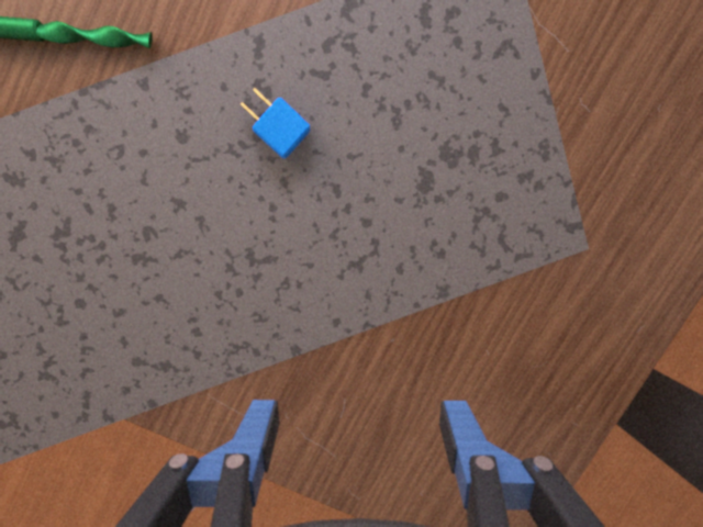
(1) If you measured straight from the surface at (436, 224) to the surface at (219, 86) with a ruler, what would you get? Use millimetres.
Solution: 185 millimetres
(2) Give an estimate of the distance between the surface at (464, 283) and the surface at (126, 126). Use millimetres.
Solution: 271 millimetres
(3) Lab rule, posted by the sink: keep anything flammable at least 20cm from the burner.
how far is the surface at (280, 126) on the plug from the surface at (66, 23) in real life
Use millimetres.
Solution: 150 millimetres
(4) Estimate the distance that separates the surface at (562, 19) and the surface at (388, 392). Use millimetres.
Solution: 308 millimetres
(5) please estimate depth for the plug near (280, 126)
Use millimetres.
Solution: 275 millimetres
